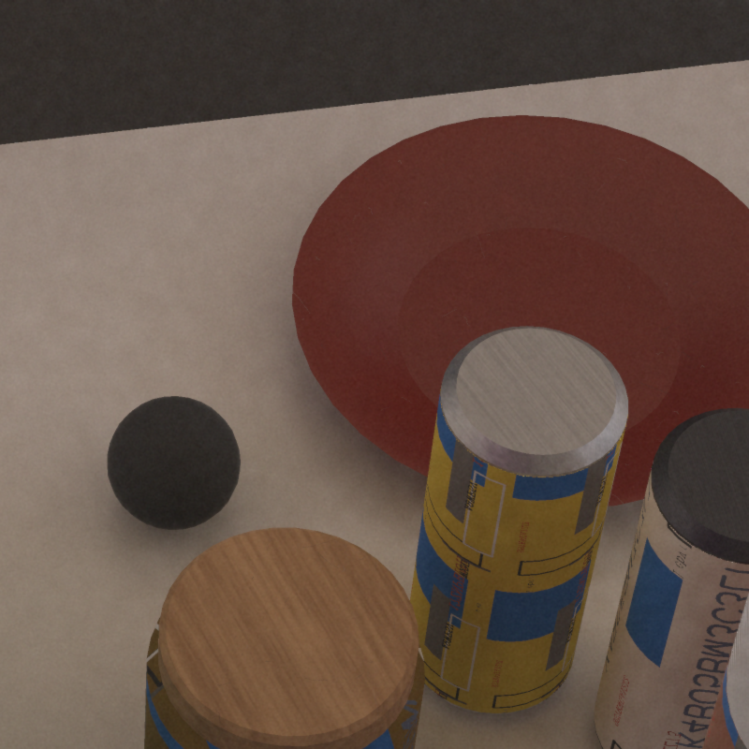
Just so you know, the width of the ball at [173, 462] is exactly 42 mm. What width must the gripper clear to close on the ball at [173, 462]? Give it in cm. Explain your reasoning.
Real span = 4.2 cm (from the question)
No estimate is needed, so the answer is 4.2 cm.
